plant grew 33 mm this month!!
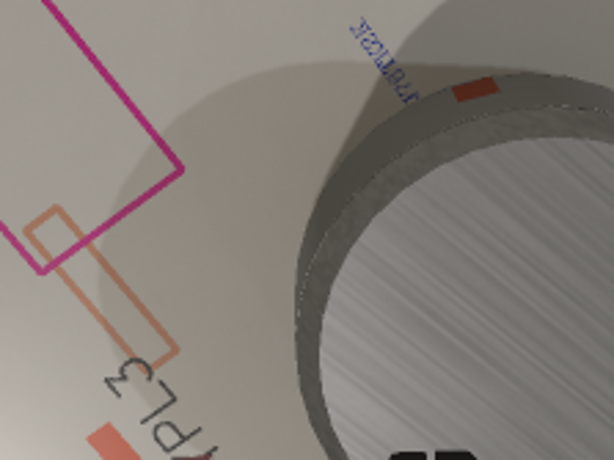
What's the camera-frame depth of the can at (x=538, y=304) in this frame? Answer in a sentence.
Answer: It's 252 mm away.
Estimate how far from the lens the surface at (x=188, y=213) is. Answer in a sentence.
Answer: It's 283 mm away.
